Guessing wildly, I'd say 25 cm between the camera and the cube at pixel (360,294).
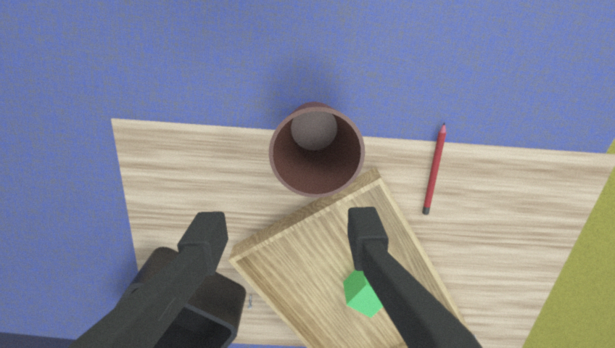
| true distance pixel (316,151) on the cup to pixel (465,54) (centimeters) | 16 |
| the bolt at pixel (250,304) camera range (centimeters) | 38 |
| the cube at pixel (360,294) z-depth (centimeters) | 33 |
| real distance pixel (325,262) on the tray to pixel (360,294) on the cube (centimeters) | 5 |
